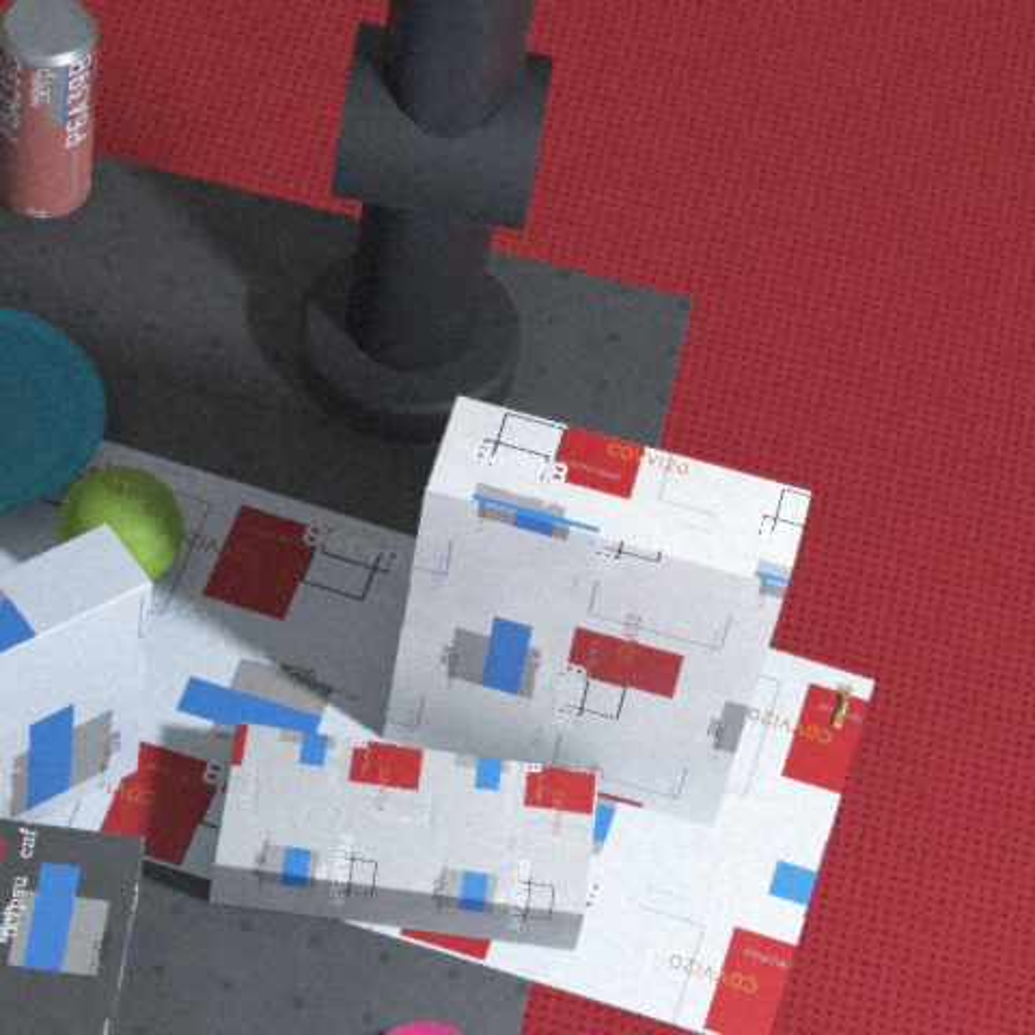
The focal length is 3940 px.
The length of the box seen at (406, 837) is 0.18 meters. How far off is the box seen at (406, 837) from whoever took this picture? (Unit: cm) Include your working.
Physical size ≈ 18.0 cm (your figure)
Endpoints: (223, 811), (590, 863)
Apparent size = √((590 - 223)² + (863 - 811)²) = 371 px
Depth = focal length × physical size / apparent size = 3940 × 18.0 / 371 = 191.2 cm
